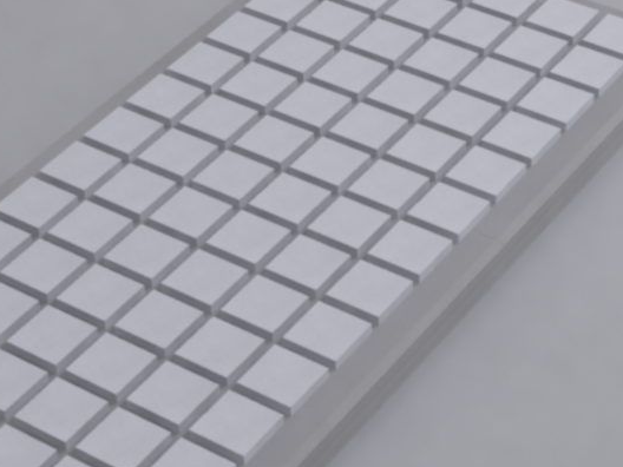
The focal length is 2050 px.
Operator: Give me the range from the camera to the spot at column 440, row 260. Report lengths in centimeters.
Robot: 53
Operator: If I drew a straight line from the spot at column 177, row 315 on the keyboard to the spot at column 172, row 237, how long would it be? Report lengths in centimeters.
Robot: 3.1
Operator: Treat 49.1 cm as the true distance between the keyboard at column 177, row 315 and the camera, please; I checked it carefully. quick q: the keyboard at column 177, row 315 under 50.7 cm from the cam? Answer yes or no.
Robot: Yes.
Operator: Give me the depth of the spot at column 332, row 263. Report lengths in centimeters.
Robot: 50.4
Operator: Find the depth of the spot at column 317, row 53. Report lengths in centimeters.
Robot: 57.3
